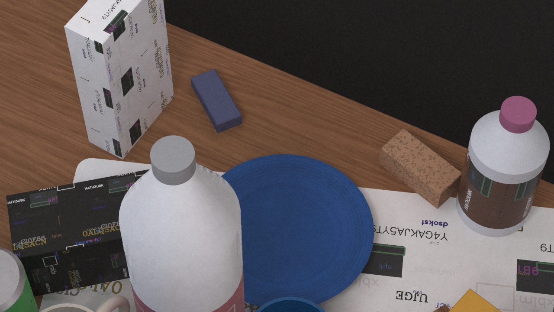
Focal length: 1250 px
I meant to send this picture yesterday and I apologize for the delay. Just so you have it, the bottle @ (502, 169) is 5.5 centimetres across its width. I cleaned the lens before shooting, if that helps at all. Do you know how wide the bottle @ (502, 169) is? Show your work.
Physical span ~ 5.5 cm, as given
There's nothing to calculate: the width is 5.5 cm.
